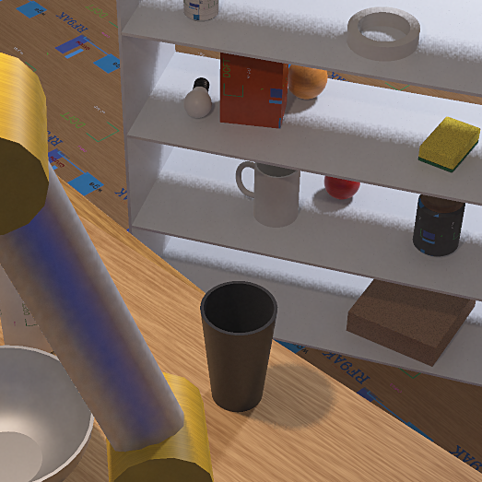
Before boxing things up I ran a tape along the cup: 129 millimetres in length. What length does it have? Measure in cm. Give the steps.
Actual span = 12.9 cm (given)
So the length is 12.9 cm.
